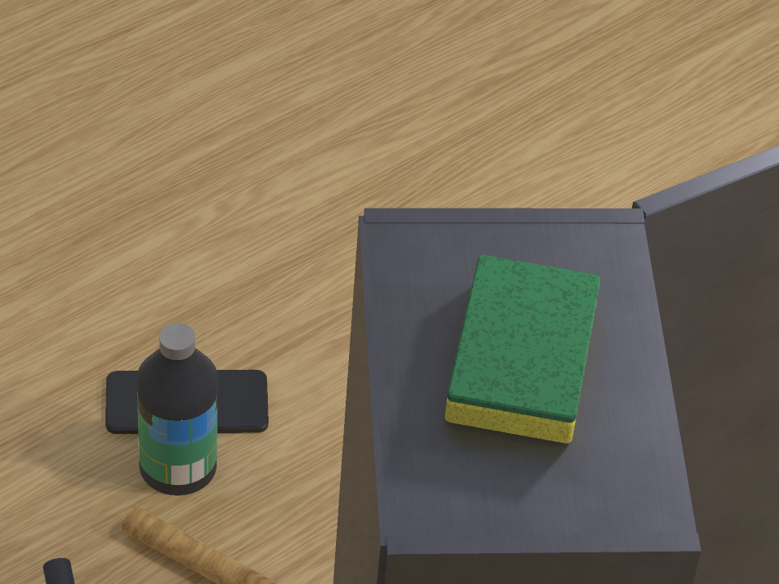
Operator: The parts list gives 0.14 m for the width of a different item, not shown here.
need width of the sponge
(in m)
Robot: Approximately 0.07 m.
